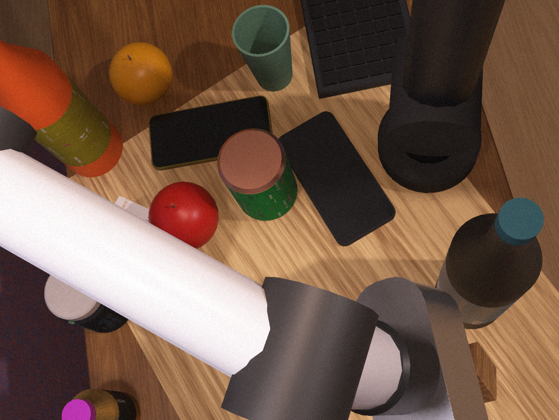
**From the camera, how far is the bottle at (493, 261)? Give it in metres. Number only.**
0.532

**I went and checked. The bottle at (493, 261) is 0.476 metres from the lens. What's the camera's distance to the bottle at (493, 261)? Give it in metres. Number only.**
0.476

